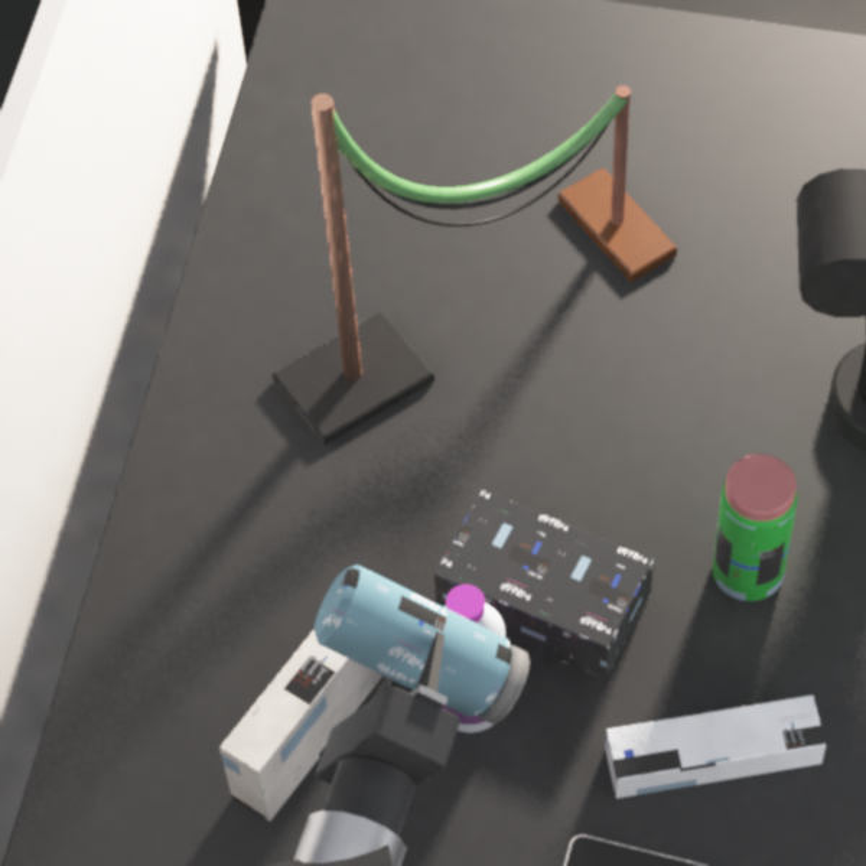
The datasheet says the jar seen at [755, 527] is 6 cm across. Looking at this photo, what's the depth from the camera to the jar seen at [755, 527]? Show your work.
Physical size ≈ 6.0 cm (from the question)
Opposite edges: (717, 522), (791, 532)
Size in pixels = √((791 − 717)² + (532 − 522)²) = 75 px
Focal length ≈ 2480 px
Depth = focal length × physical size ÷ size in pixels = 2480 × 6.0 ÷ 75 = 198.4 cm
